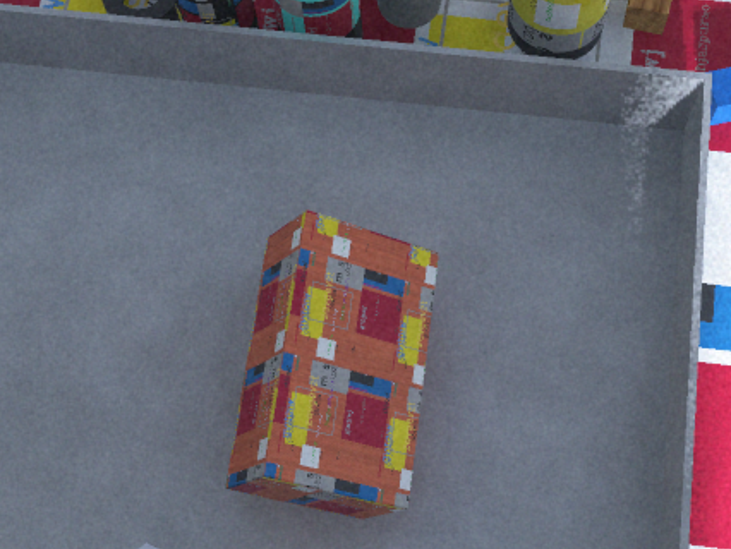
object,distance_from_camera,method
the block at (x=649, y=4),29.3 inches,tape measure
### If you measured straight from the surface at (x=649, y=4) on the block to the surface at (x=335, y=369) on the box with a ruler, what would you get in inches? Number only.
11.3

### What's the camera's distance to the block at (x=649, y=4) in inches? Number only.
29.3

